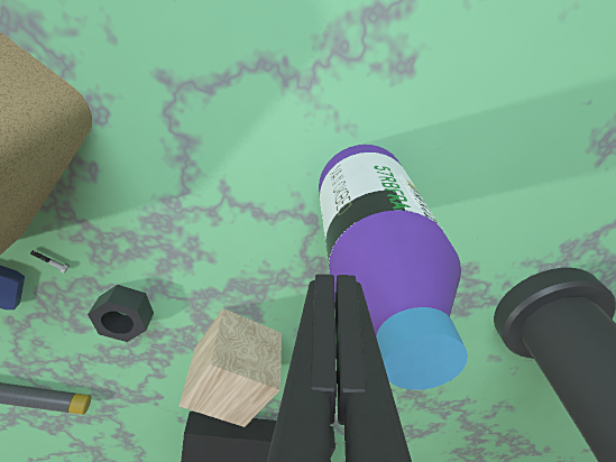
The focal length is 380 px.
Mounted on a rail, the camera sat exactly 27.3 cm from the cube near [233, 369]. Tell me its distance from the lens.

27.3 cm

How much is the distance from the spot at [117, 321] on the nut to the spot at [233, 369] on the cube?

11.1 cm

